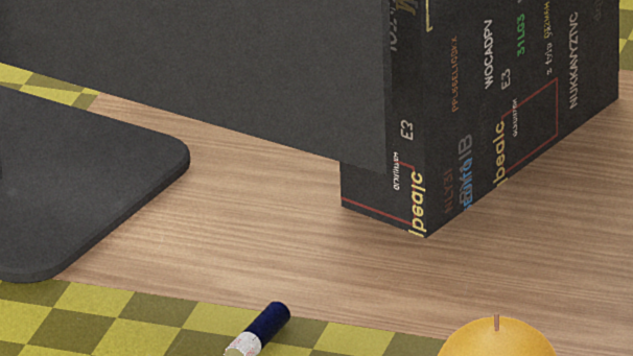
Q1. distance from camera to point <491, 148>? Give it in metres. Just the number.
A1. 2.06

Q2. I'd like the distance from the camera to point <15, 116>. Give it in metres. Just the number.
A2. 2.15

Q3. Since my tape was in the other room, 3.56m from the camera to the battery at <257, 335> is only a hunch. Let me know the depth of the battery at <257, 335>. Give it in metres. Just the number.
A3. 1.94

